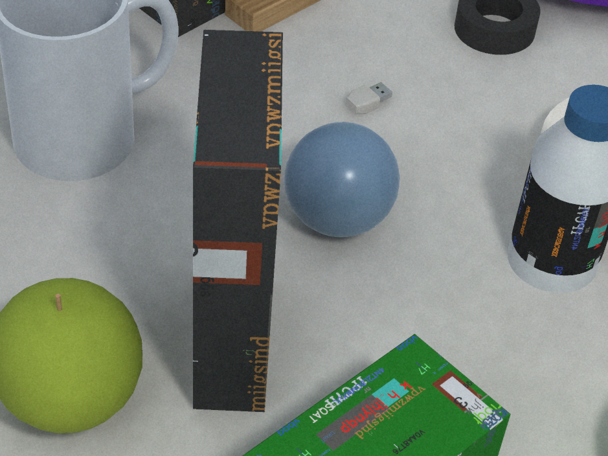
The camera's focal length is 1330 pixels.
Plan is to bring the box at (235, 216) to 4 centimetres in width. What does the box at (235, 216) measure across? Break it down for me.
Depth ≈ 59.3 cm
Edges: (193, 219), (277, 221)
Apparent span = sqrt((277 - 193)^2 + (221 - 219)^2) = 84 px
Physical span = depth * apparent span / focal length = 59.3 * 84 / 1330 = 3.7 cm
